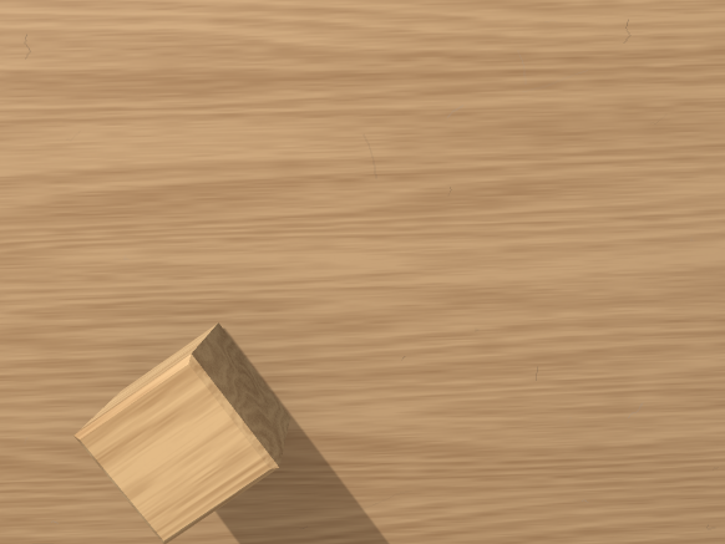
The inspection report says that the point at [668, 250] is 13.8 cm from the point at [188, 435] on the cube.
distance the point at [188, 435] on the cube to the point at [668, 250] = 13.8 cm
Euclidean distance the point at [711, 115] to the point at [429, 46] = 8 cm
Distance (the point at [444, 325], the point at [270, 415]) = 5.4 cm
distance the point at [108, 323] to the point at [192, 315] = 2.4 cm
